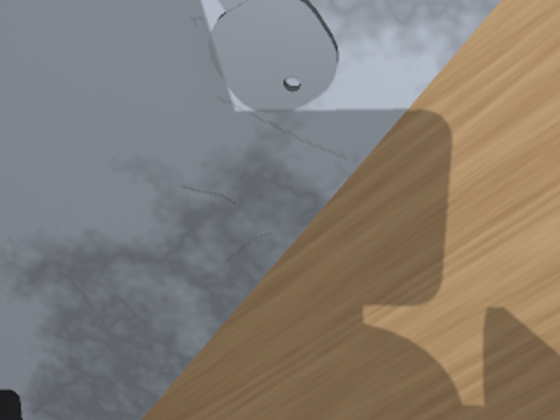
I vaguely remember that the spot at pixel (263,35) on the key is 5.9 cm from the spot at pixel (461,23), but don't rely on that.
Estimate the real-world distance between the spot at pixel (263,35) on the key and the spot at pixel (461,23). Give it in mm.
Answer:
Looks like 43 millimeters.
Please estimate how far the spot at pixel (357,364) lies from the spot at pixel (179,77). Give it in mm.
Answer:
Around 97 millimeters, point to point.
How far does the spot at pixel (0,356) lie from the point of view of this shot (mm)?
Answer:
It's about 288 millimeters away.
